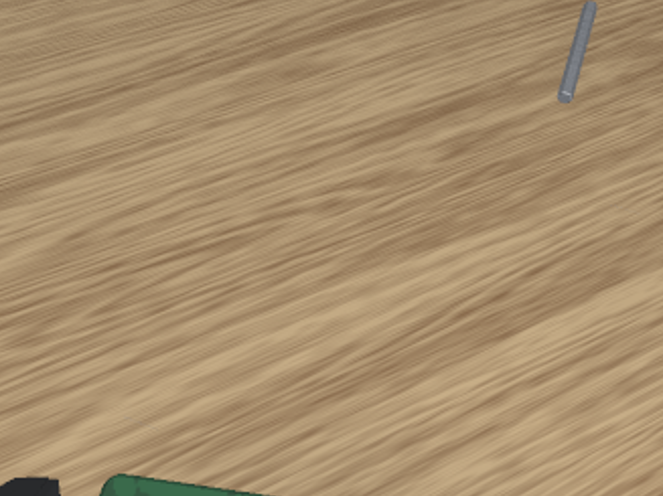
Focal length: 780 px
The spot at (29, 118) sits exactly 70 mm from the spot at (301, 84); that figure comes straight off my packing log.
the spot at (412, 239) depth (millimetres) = 180
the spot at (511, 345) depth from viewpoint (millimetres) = 164
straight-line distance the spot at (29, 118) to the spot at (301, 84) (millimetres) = 70
